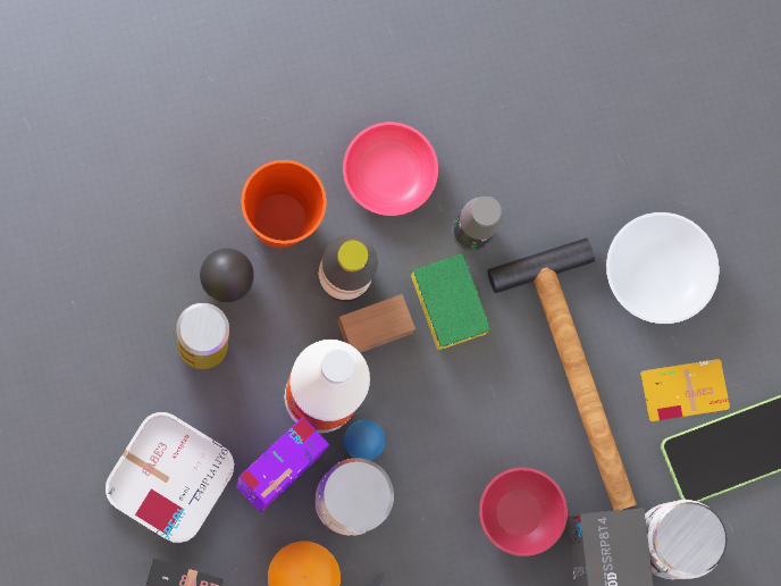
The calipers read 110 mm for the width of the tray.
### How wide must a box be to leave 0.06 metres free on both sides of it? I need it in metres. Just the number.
0.23

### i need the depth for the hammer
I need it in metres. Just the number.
2.34

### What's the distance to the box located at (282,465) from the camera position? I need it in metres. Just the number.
2.16

